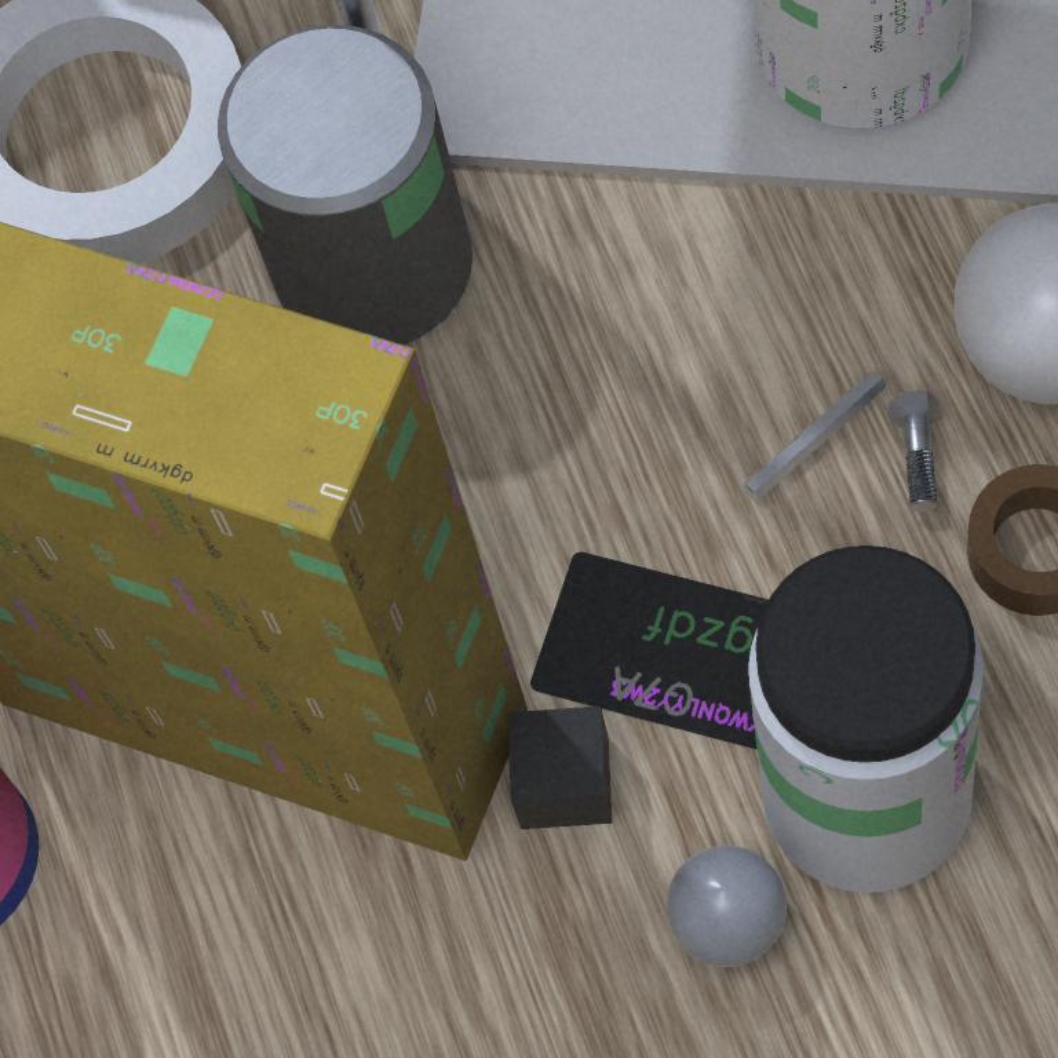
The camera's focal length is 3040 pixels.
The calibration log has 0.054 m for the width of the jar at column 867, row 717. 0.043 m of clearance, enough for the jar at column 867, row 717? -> No.
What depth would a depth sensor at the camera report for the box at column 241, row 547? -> 0.643 m.
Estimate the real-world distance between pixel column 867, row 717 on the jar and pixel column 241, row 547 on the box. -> 0.157 m.
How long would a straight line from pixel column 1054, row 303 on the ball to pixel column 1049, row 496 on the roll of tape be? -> 0.058 m.
